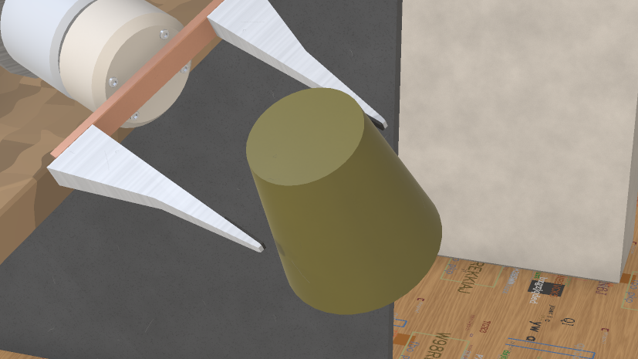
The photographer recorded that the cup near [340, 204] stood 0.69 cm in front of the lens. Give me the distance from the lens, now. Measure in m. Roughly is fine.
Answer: I think there's been a mix-up: it looks like 0.69m, not 0.69 cm.
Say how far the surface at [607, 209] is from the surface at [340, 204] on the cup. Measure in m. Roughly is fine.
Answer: 1.37m.
